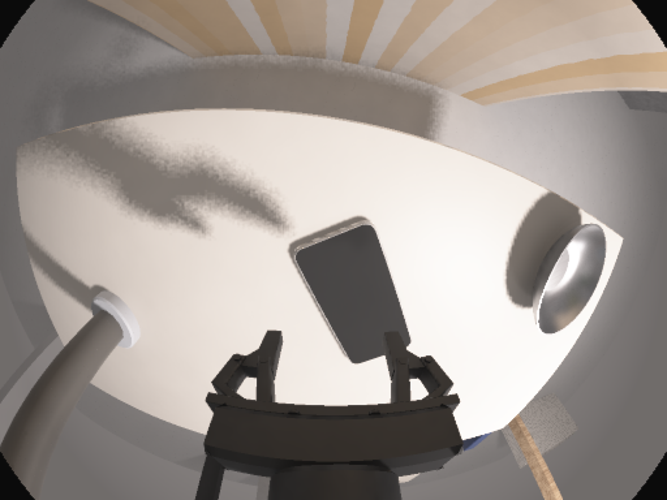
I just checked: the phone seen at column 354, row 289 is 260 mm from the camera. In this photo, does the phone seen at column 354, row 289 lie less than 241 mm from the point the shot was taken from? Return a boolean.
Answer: false
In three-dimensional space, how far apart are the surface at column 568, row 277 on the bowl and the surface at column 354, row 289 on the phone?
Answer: 387 mm
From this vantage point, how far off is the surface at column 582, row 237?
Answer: 236 mm
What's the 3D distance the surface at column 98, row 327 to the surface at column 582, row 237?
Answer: 749 mm
